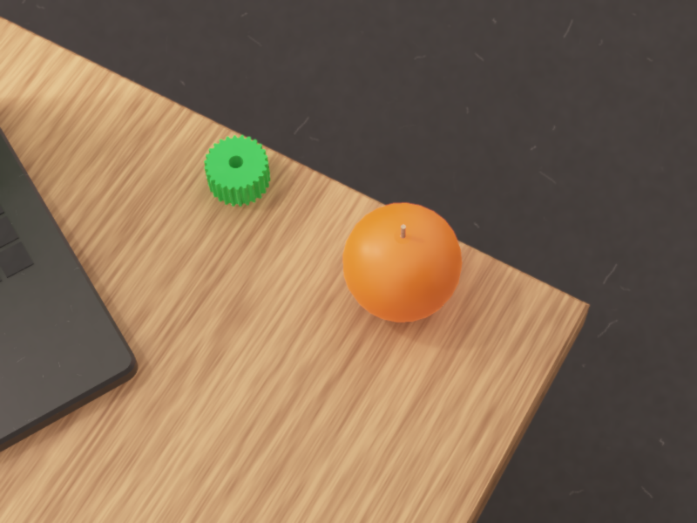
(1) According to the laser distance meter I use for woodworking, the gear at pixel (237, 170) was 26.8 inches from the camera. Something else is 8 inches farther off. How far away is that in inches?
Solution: 34.8 inches
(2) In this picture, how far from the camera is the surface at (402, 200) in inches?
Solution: approximately 55.2 inches
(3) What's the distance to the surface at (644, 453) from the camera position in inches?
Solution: approximately 49.8 inches
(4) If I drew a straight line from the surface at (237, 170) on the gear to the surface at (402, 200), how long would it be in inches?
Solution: approximately 28.7 inches
